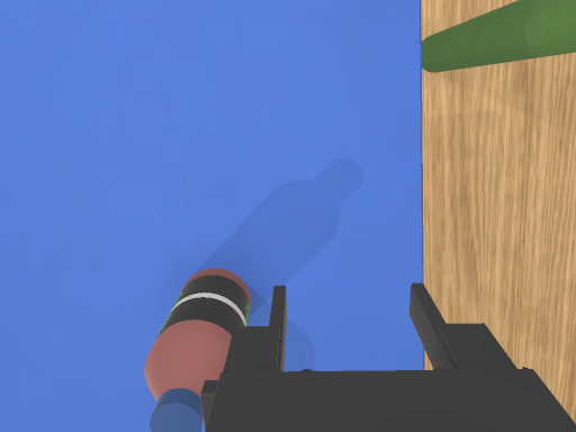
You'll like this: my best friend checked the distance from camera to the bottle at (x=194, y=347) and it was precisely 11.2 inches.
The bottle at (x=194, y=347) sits 11.2 inches from the camera.
